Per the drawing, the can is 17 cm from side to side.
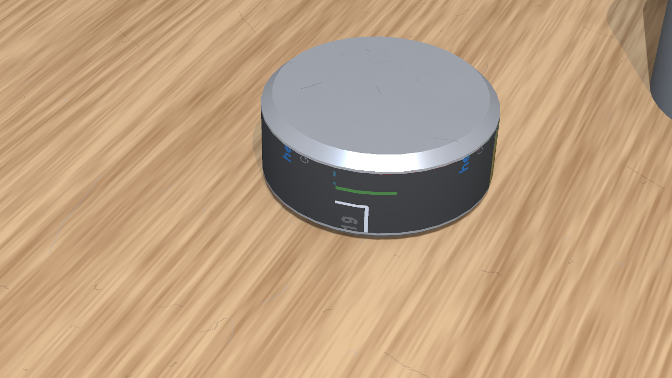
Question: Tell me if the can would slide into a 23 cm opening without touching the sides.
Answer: yes

